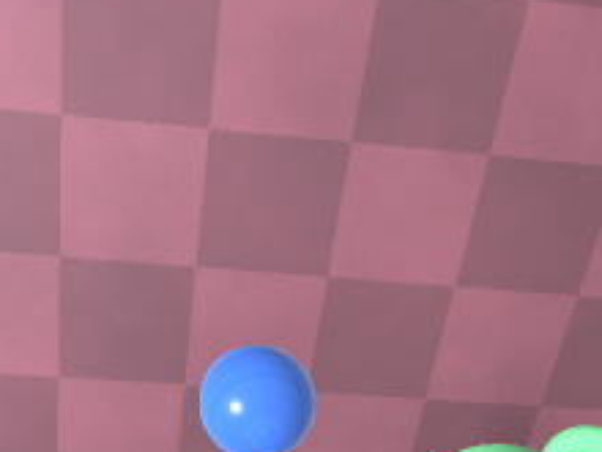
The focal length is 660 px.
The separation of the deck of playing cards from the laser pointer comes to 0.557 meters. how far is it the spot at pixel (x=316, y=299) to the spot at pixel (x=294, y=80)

0.075 meters.

